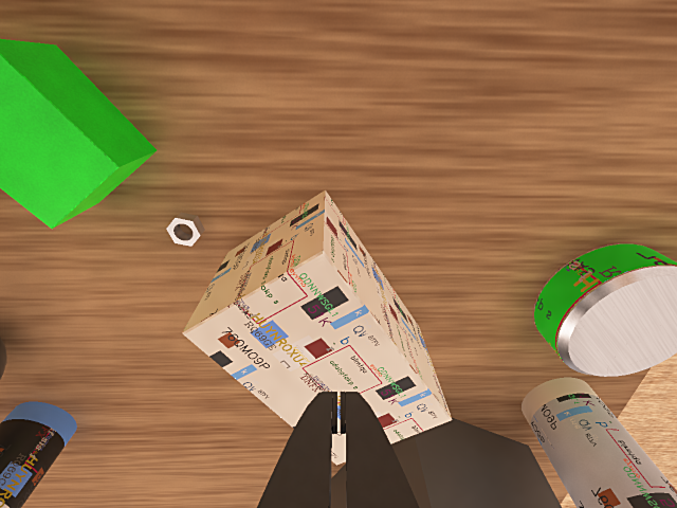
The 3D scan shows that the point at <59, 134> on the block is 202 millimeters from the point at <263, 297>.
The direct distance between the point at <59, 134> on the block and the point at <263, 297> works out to 202 millimeters.
